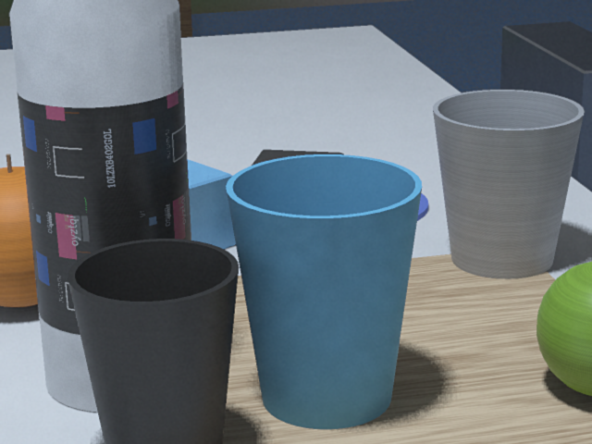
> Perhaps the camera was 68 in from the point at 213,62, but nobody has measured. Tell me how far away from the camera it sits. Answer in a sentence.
The range from the camera to the point at 213,62 is 50.3 in.
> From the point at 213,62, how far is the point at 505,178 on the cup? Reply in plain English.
Straight-line distance, the point at 505,178 on the cup to the point at 213,62: 23.5 in.
